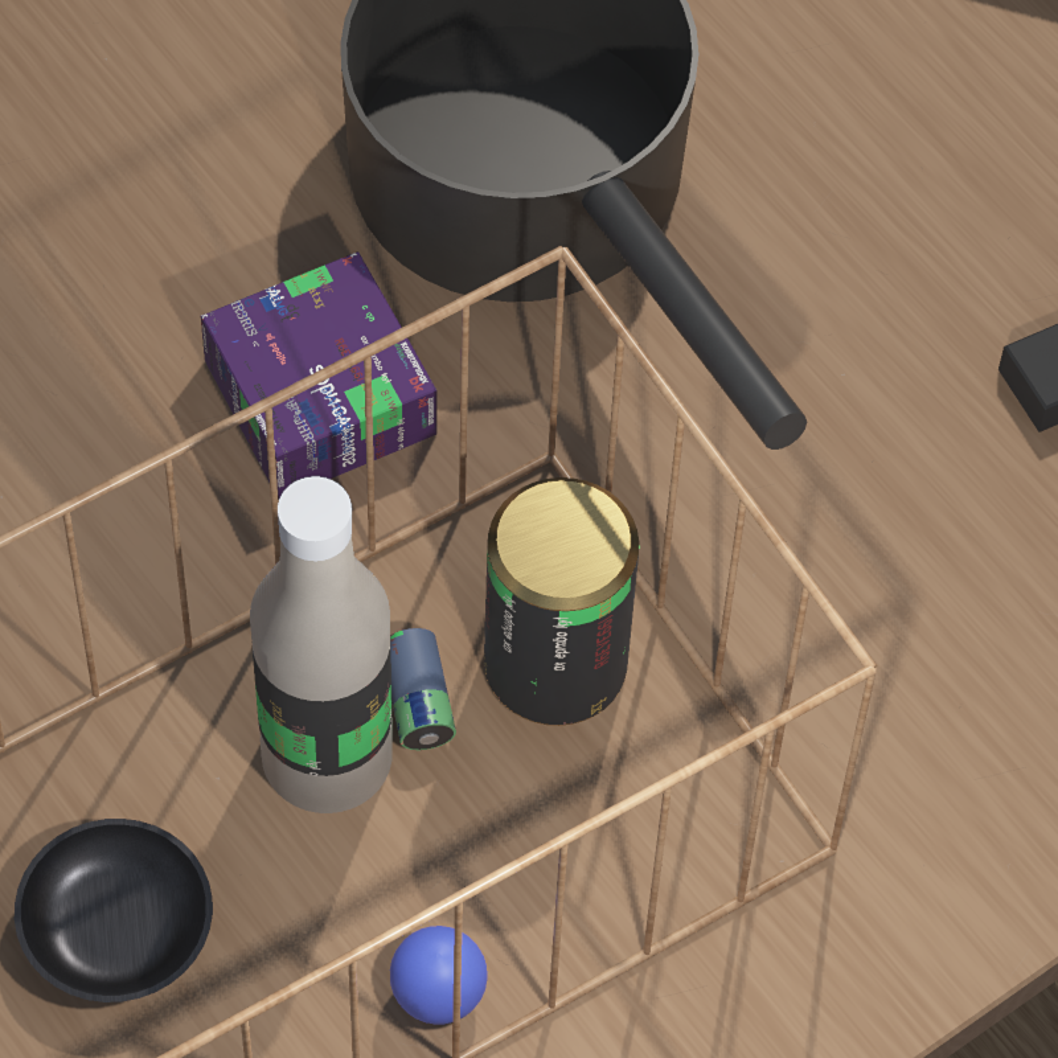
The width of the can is 0.06m.
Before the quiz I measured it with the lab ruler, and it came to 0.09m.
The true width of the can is 0.09m.
